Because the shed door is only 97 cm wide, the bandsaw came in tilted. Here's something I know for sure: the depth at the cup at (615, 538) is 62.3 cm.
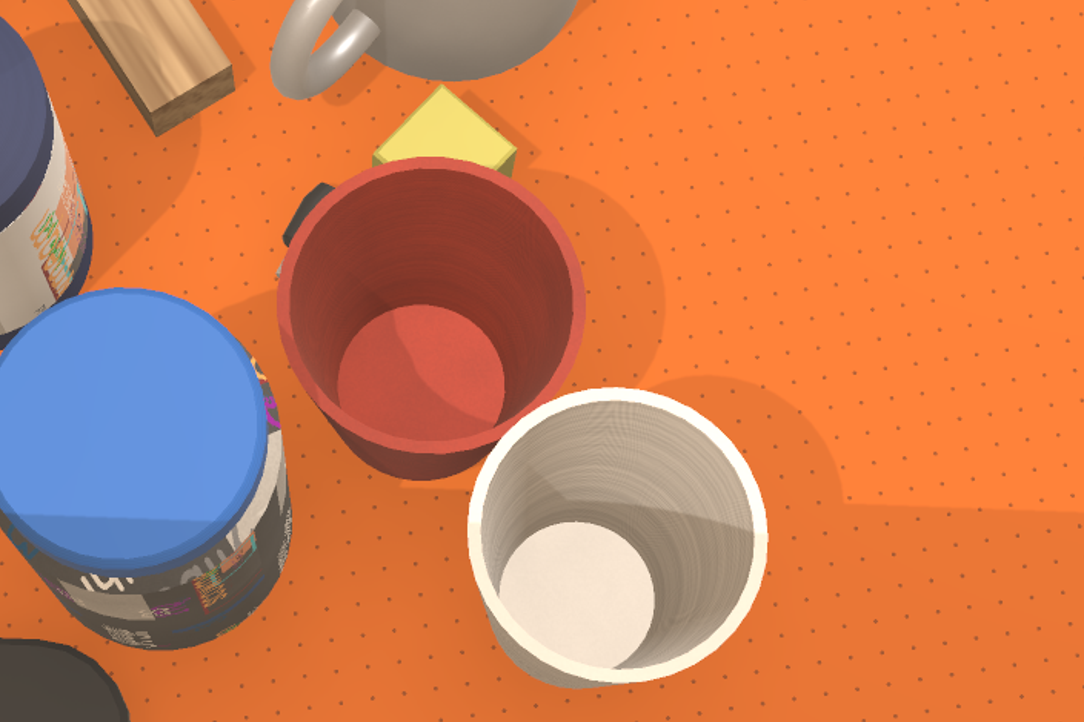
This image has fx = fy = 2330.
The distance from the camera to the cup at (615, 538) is 62.3 cm.
